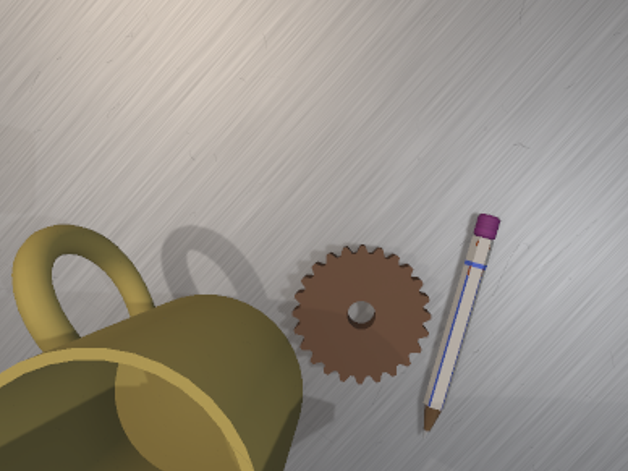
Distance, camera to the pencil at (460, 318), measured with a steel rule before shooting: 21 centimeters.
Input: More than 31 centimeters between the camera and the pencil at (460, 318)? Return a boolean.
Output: False
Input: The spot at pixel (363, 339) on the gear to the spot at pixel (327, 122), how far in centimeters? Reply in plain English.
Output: 9 centimeters
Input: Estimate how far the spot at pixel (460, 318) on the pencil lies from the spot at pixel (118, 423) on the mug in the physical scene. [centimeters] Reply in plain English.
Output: It comes to 14 centimeters.
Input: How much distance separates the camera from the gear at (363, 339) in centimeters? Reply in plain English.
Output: 21 centimeters from the camera.
